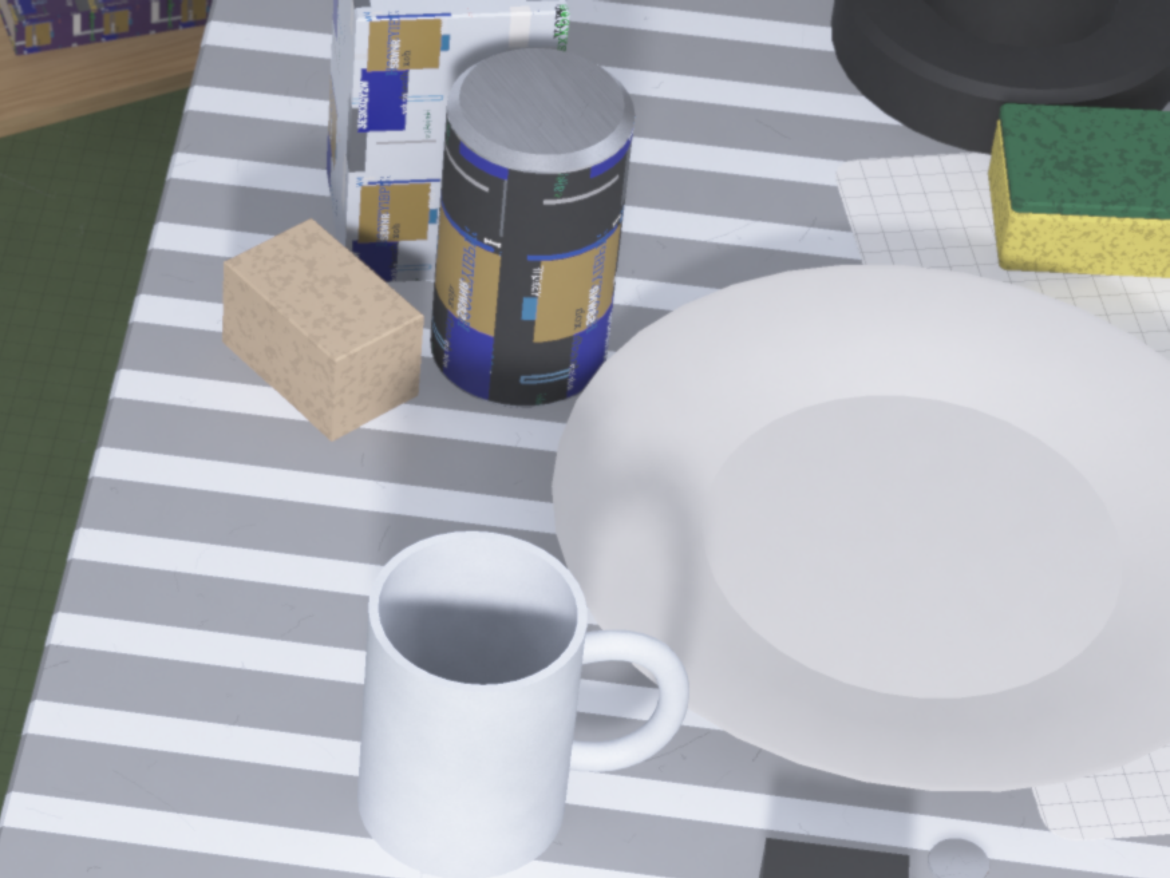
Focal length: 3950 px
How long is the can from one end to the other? 0.13 meters
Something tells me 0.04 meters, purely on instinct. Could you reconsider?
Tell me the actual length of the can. 0.13 meters
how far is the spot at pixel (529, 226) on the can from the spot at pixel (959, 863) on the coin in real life 0.27 meters
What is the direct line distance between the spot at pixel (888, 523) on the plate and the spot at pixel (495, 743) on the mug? 0.23 meters
